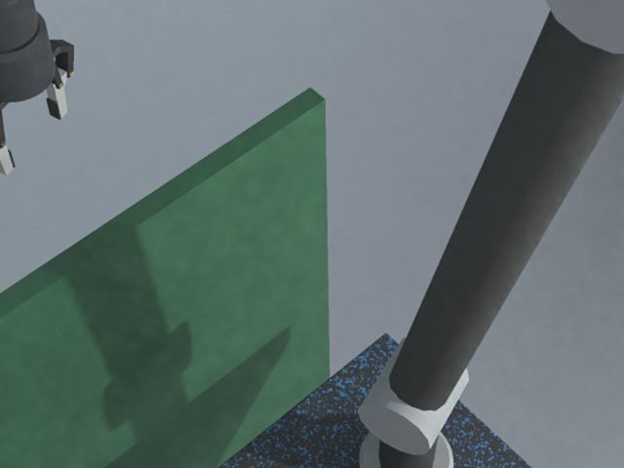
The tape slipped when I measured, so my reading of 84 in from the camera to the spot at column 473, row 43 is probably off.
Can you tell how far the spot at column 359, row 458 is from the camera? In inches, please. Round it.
I'd say 40 in.
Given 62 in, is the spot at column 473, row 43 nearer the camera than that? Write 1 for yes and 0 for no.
0
